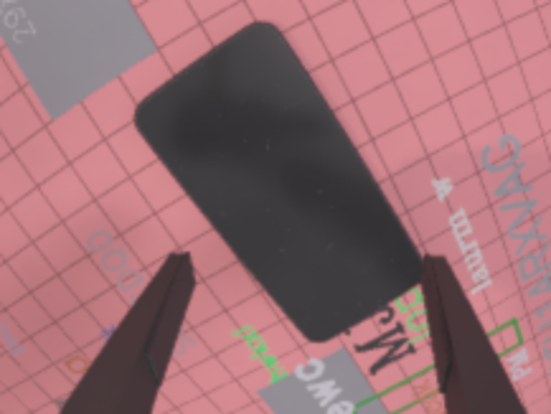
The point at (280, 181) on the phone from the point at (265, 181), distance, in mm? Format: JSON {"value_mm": 7}
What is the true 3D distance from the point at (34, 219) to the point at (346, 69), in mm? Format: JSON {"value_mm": 164}
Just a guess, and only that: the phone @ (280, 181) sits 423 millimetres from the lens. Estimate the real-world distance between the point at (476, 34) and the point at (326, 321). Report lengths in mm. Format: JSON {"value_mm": 161}
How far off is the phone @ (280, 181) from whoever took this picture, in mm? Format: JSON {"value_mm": 228}
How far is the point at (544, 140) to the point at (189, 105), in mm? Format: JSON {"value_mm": 179}
